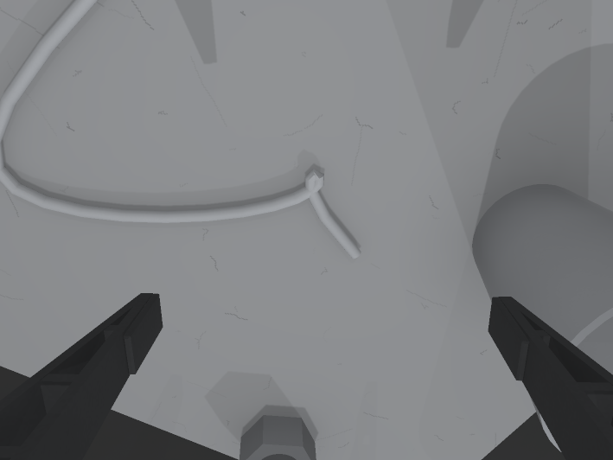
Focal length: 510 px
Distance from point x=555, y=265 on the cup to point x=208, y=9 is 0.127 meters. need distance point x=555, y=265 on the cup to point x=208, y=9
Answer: 0.127 meters.
